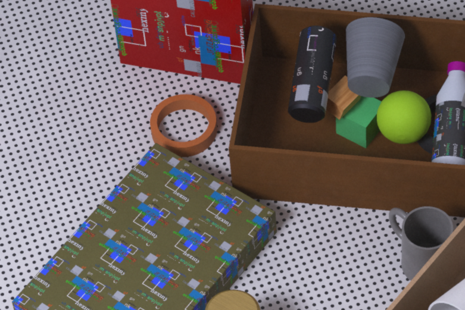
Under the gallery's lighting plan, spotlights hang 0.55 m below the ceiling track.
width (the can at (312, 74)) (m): 0.05
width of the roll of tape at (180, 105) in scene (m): 0.09
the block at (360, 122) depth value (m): 3.1
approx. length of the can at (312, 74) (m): 0.14
